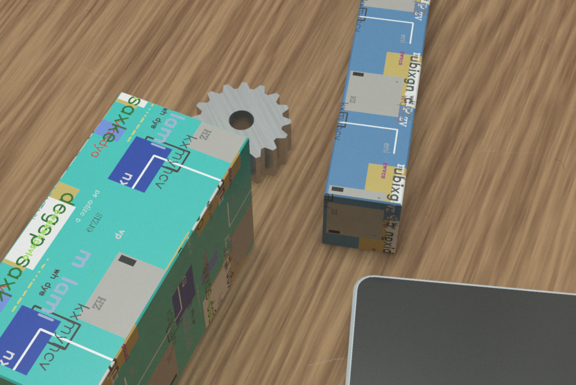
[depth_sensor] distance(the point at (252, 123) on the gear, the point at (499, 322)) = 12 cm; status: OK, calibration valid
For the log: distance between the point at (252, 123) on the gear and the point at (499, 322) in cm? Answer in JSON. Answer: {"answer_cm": 12}
